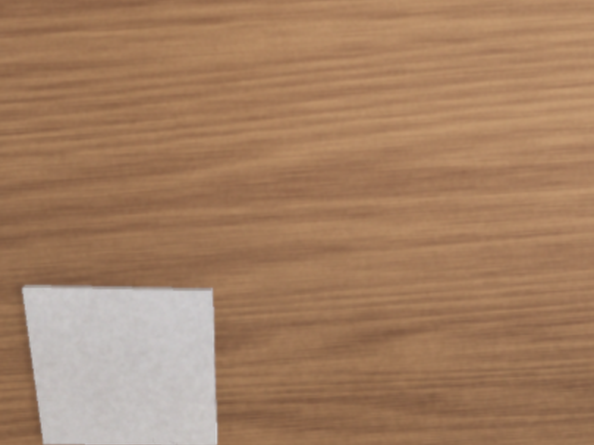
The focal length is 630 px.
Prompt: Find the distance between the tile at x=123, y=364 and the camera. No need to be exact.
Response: 21 centimetres

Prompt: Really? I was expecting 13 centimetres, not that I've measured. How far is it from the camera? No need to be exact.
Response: 21 centimetres

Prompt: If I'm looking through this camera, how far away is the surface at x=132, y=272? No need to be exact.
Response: 20 centimetres

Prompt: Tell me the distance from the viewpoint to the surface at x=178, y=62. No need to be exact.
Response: 18 centimetres

